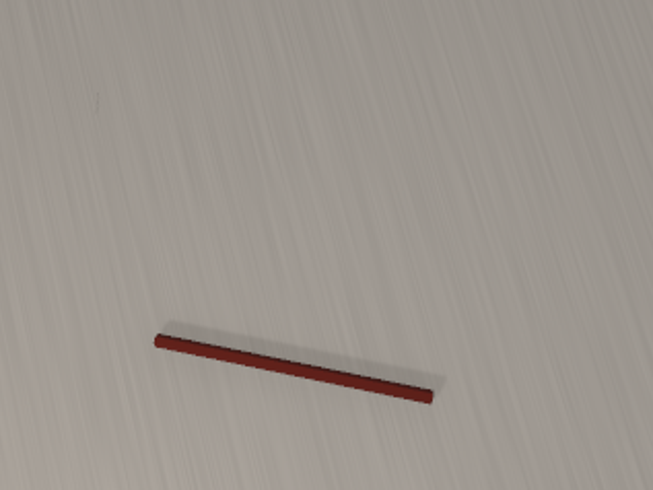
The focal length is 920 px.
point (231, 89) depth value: 25.8 cm
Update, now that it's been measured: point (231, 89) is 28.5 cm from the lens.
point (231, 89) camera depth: 28.5 cm
